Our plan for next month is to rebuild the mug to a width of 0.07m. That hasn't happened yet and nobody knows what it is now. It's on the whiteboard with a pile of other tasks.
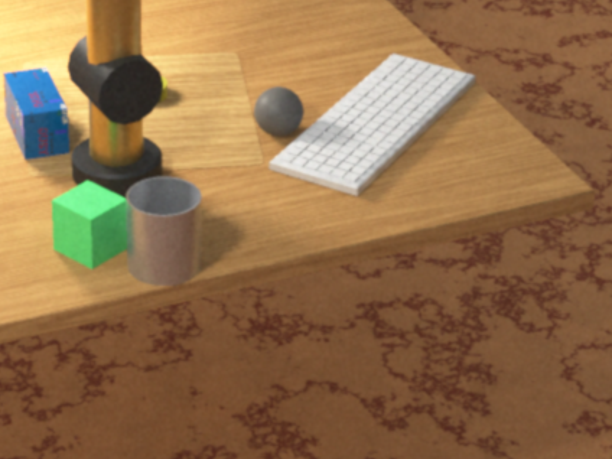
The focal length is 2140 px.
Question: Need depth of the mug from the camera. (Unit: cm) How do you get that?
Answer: True span ≈ 8.8 cm
Edge pixels: (127, 230), (201, 230)
Apparent span = 201 - 127 = 74 px
Depth = focal length × true span / apparent span = 2140 × 8.8 / 74 = 254.5 cm
